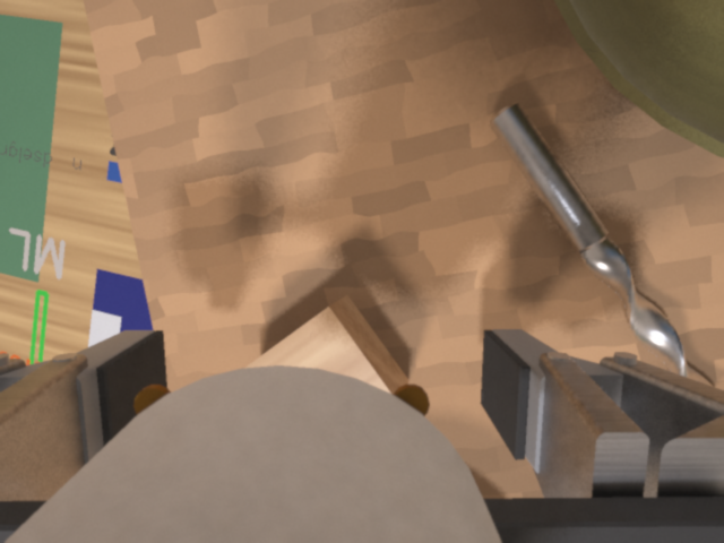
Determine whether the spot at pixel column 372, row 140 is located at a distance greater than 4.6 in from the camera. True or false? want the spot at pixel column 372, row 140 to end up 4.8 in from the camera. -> true
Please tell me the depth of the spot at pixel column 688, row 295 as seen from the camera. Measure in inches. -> 5.6 in
